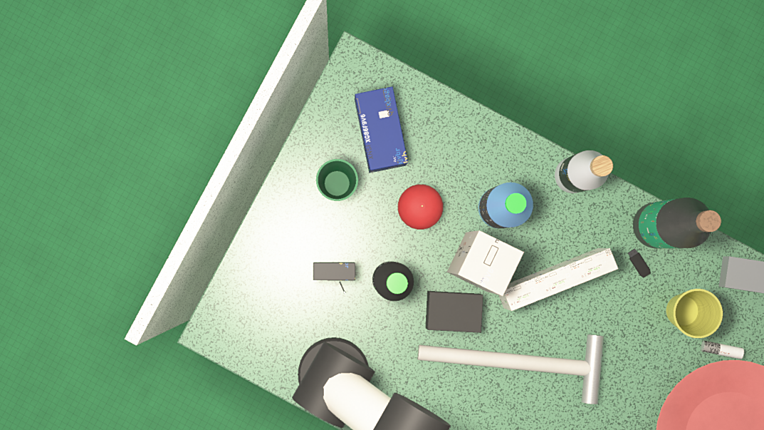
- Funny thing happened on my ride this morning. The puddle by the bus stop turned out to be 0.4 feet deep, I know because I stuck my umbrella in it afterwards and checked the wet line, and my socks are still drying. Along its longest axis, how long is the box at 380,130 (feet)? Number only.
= 0.4
